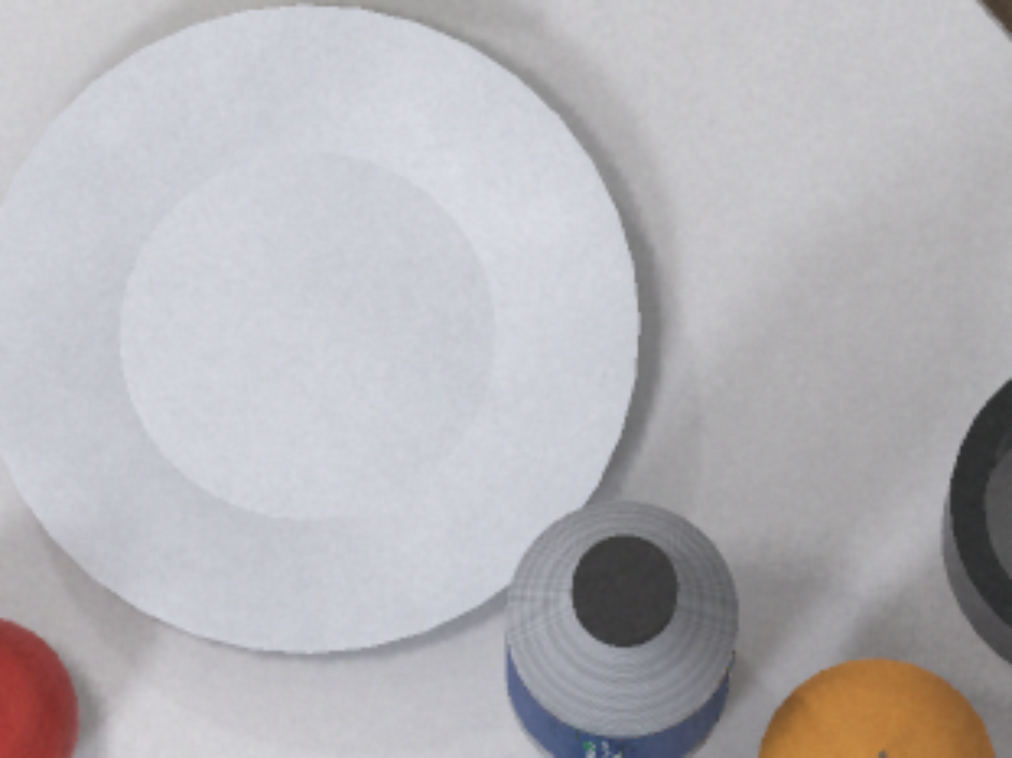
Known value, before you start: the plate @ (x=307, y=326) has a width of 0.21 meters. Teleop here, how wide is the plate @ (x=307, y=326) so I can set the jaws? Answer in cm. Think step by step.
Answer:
Real span = 21.0 cm (as stated)
So the width is 21.0 cm.
